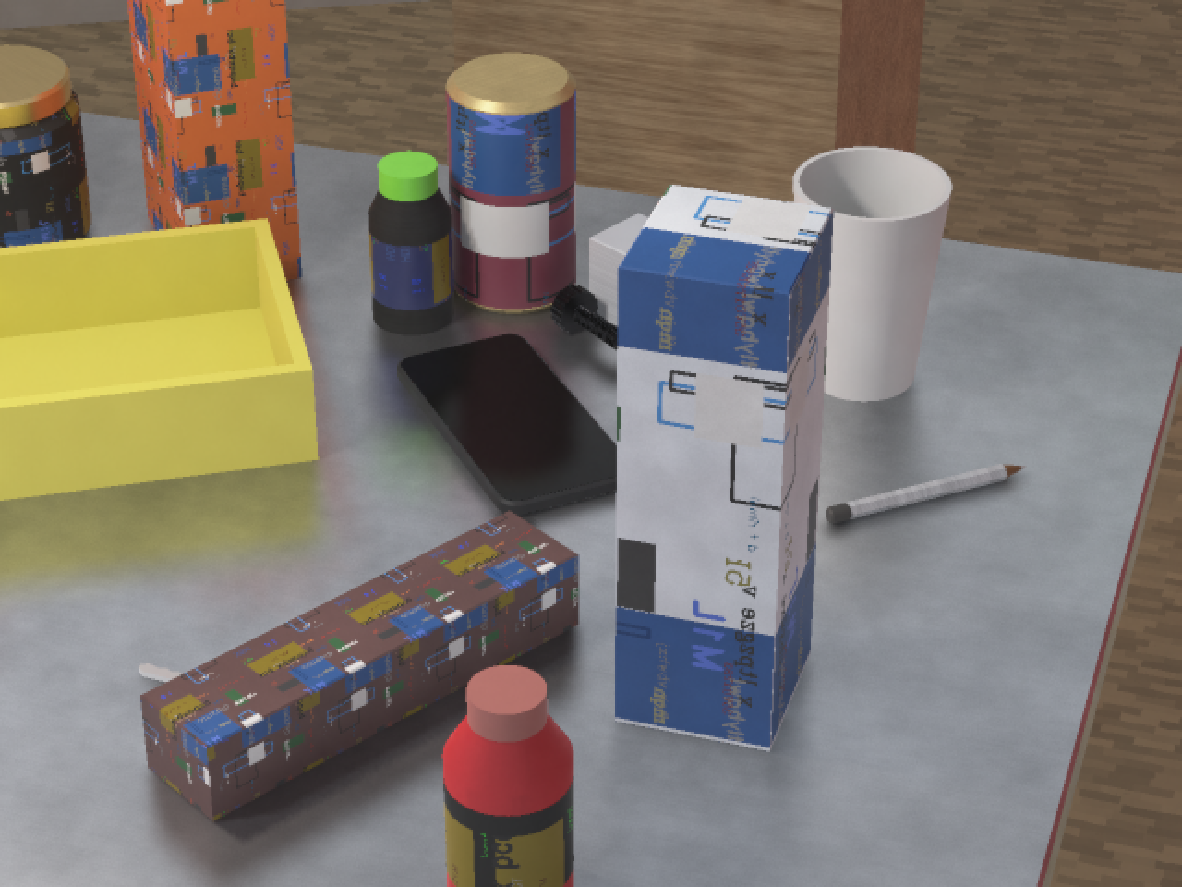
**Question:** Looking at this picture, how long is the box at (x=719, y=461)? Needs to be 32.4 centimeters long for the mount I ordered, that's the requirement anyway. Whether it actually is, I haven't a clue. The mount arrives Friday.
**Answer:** Roughly 23 centimeters

